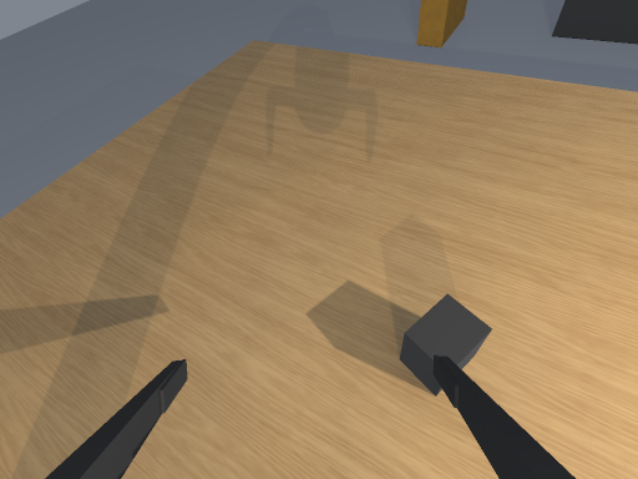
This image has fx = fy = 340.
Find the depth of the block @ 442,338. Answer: 219 millimeters.
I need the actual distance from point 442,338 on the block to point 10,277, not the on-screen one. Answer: That's roughly 439 millimeters.
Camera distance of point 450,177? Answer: 381 millimeters from the camera.
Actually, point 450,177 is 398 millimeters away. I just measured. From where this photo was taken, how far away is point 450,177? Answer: That's 398 millimeters.
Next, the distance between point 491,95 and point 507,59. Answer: It comes to 1904 millimeters.
